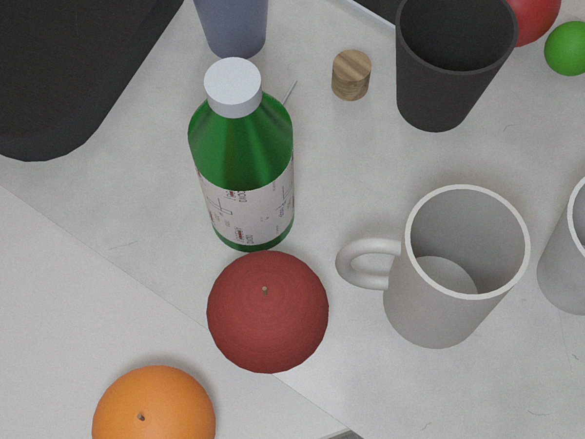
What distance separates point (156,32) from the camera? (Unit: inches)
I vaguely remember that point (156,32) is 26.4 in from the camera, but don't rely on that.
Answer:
22.6 in.
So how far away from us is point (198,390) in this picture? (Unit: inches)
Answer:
16.3 in.
